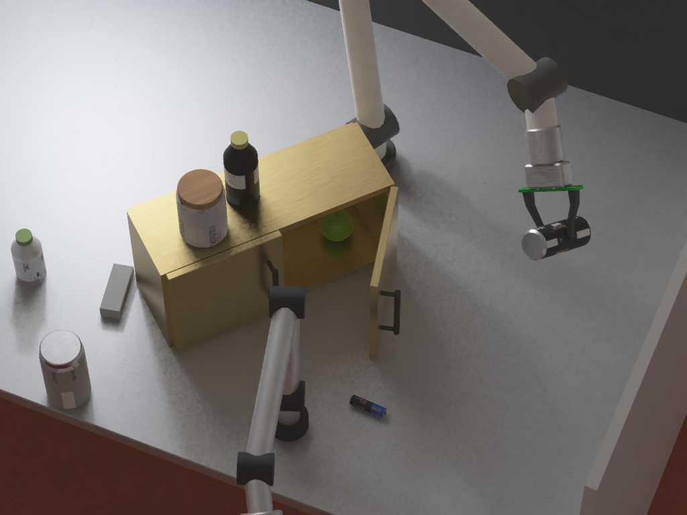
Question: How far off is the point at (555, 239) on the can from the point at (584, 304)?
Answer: 0.34 m

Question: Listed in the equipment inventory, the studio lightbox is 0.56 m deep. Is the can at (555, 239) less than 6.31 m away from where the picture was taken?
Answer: yes

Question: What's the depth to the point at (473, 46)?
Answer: Estimated at 3.87 m.

